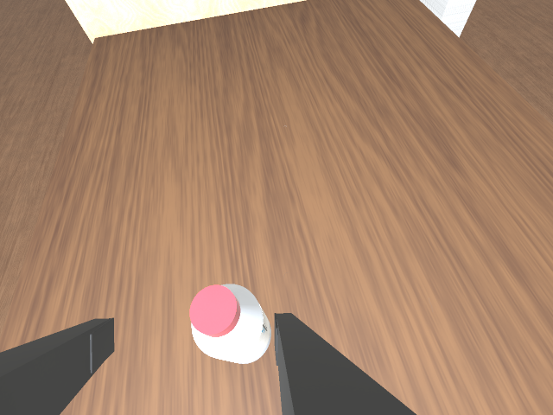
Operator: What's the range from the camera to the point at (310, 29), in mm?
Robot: 564 millimetres
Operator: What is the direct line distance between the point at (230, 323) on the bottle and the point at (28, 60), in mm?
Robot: 2677 millimetres
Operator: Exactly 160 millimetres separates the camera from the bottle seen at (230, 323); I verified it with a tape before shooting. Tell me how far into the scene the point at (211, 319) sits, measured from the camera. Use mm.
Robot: 162 millimetres
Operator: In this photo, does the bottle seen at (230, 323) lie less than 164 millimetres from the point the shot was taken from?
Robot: Yes
